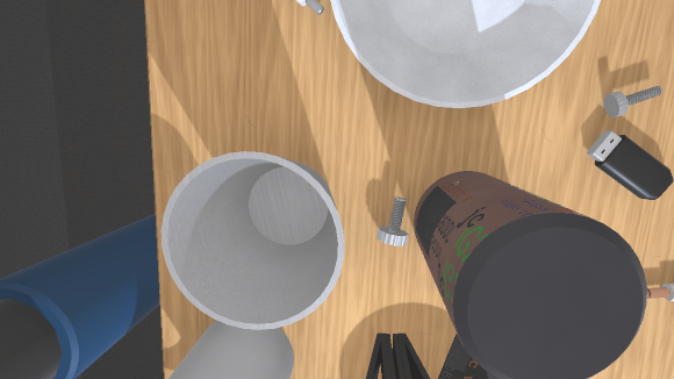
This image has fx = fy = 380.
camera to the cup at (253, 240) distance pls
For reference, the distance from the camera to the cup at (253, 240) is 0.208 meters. 0.208 meters
